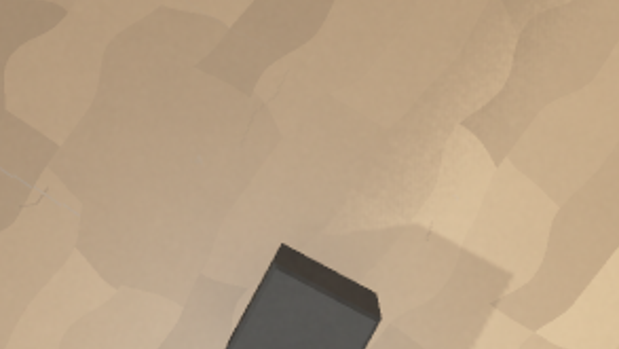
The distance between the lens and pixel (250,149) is 271 millimetres.
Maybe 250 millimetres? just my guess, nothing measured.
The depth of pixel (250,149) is 271 millimetres.
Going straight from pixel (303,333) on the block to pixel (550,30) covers 119 millimetres.
